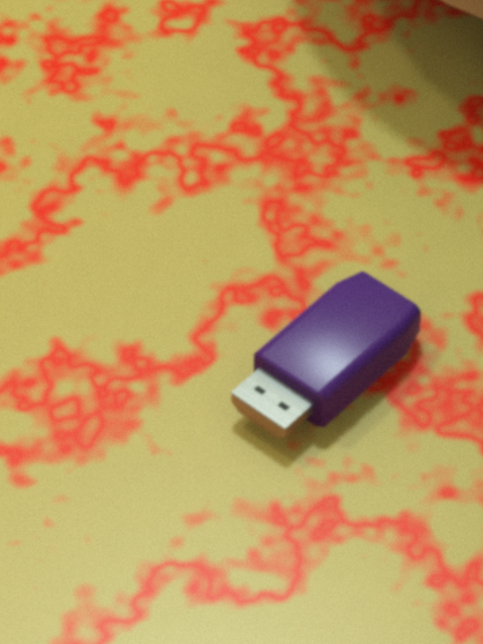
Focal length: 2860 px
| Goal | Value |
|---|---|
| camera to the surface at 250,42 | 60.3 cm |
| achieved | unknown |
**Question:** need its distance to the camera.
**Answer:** 63.6 cm

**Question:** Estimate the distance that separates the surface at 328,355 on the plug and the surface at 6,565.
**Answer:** 7.6 cm

